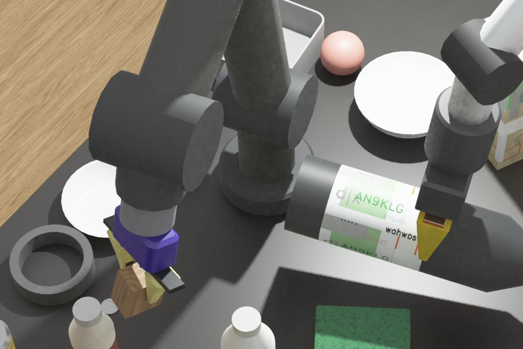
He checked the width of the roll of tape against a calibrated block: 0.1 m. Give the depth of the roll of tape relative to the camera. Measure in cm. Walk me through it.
Physical span = 10.0 cm (given)
Edges: (12, 275), (92, 254)
Apparent span = sqrt((92 - 12)^2 + (275 - 254)^2) = 83 px
Focal length: about 1540 px
Depth = focal length * physical span / apparent span = 1540 * 10.0 / 83 = 185.5 cm
